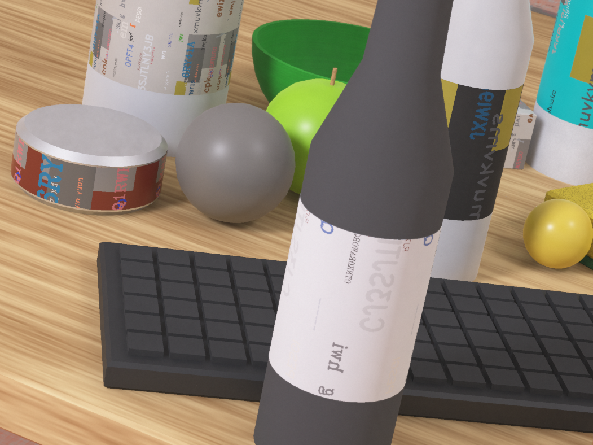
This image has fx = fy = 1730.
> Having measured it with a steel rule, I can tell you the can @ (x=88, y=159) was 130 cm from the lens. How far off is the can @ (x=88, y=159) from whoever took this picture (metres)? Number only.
1.3
